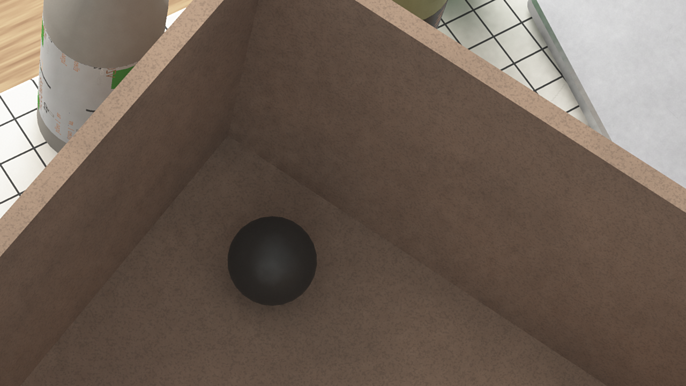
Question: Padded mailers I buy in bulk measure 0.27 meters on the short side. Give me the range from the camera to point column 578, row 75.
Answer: about 1.083 meters

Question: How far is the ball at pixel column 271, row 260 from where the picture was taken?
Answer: about 0.967 meters

